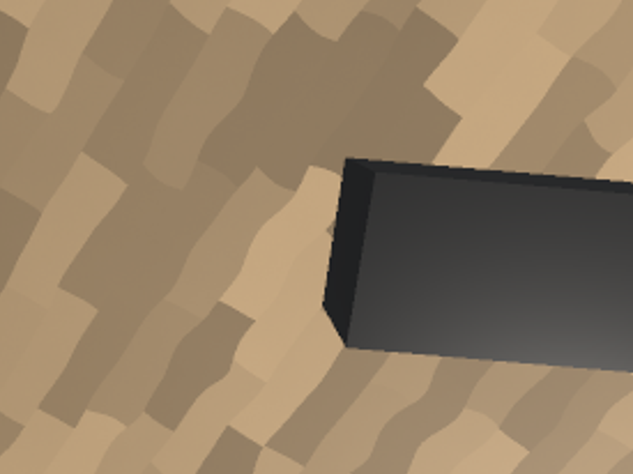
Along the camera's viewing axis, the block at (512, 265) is 15 cm out.
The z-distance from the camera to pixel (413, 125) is 17 cm.
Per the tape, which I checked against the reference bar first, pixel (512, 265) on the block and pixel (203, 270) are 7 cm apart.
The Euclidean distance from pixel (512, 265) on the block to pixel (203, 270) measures 7 cm.
